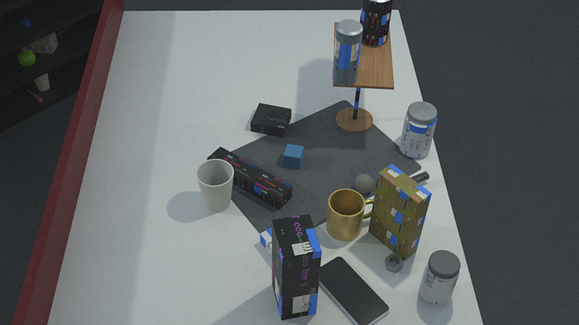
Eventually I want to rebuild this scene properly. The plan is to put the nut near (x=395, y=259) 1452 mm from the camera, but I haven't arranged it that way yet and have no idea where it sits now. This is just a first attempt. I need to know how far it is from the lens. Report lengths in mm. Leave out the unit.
1310

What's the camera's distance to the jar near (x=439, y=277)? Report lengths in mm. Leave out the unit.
1185

